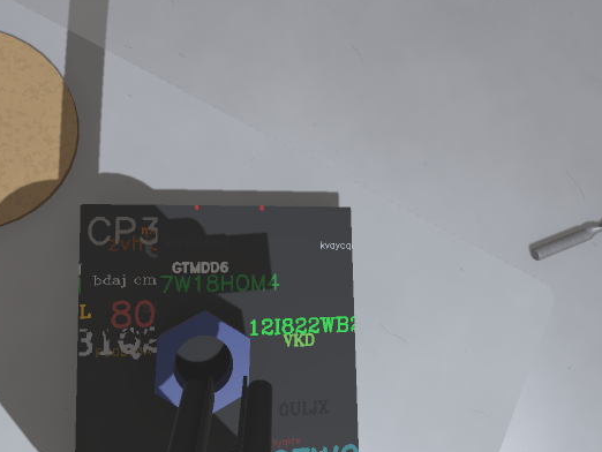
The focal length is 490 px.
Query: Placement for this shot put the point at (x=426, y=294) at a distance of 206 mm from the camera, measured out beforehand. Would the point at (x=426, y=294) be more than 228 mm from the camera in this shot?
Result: no
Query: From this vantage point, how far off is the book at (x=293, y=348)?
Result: 177 mm
